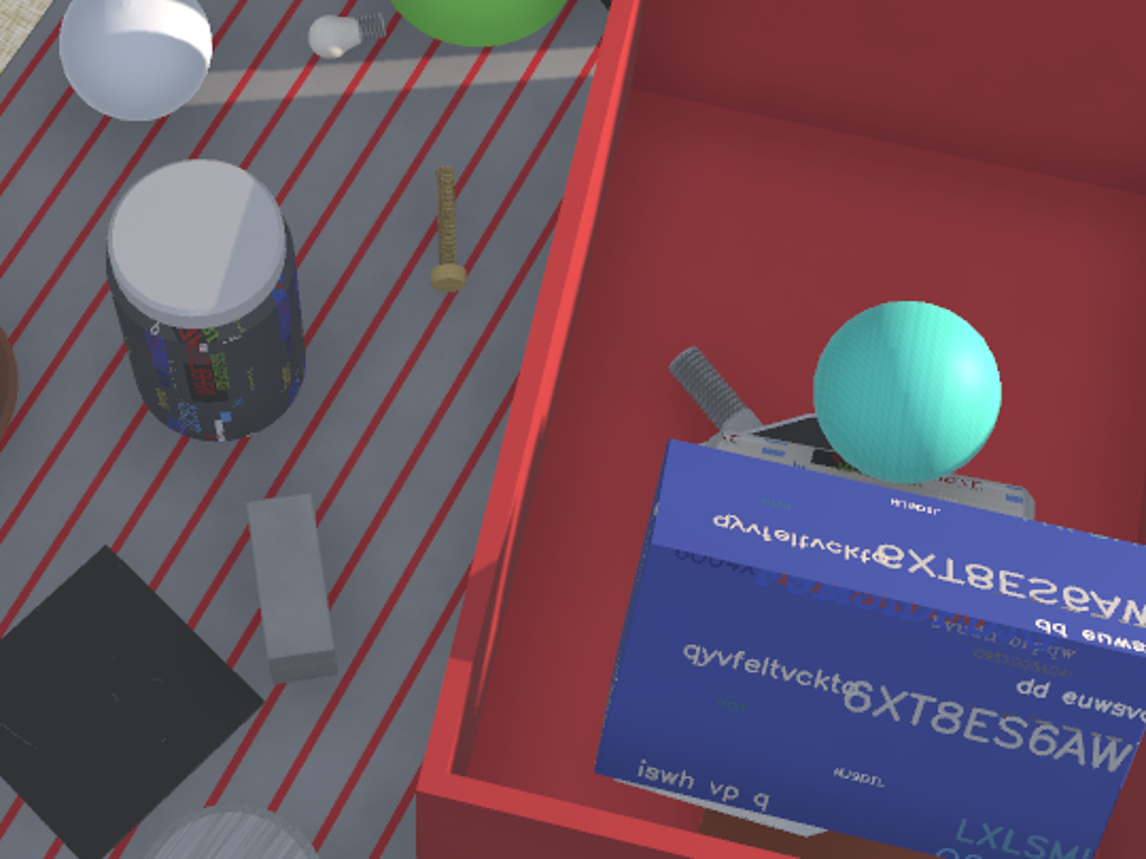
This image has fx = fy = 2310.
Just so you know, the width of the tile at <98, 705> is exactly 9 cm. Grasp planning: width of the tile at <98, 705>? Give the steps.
True size = 9.0 cm (as stated)
So the width is 9.0 cm.
